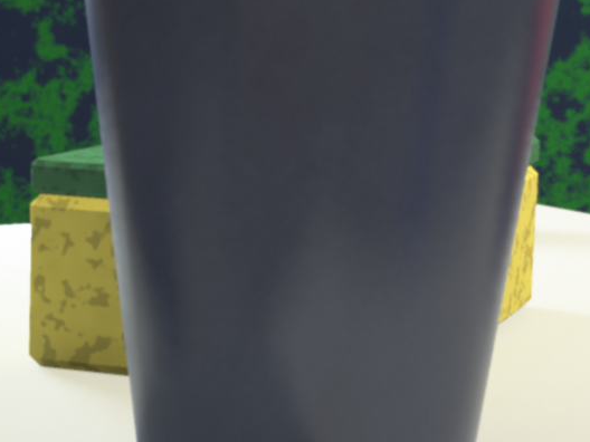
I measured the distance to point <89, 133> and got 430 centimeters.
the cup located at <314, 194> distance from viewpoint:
25.2 centimeters
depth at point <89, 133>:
430 centimeters
